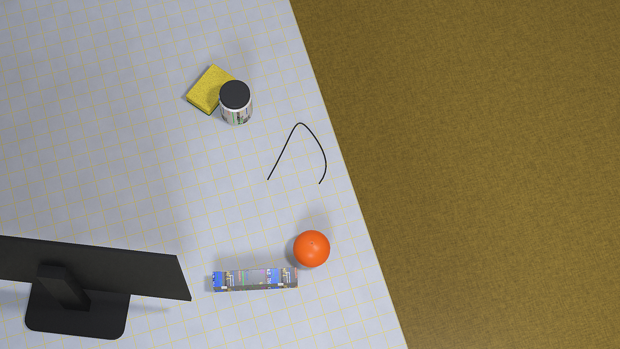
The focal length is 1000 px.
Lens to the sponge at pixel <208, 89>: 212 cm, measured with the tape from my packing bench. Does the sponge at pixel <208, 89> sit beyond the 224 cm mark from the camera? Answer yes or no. No
